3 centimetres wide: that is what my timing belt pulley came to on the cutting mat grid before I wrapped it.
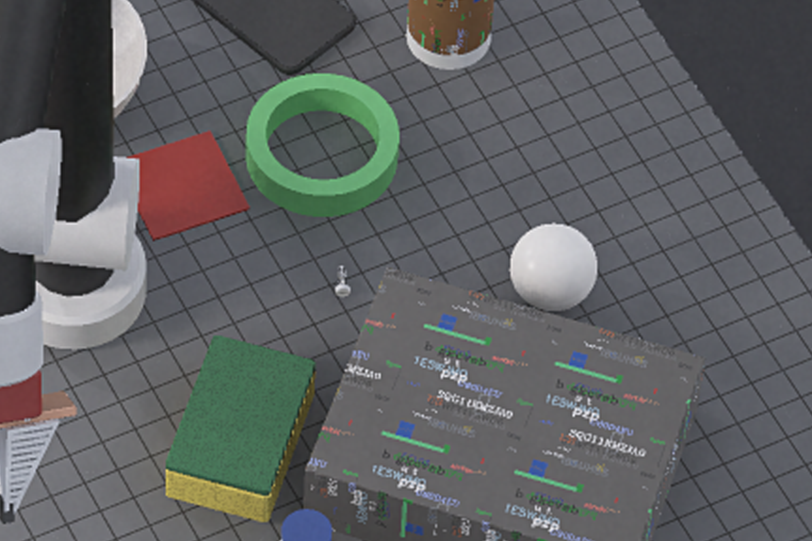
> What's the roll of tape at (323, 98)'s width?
Just about 10 centimetres.
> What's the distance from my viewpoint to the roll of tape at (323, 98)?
Around 330 centimetres.
